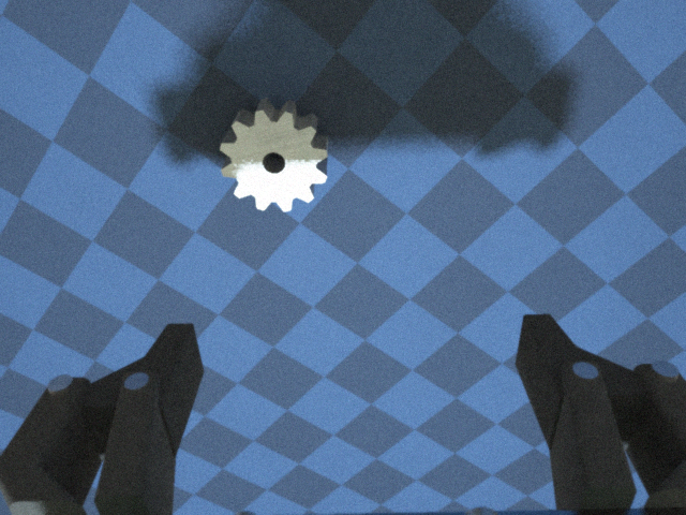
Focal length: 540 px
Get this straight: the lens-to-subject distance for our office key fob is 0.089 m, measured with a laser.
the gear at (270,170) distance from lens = 0.189 m
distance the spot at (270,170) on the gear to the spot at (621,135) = 0.126 m
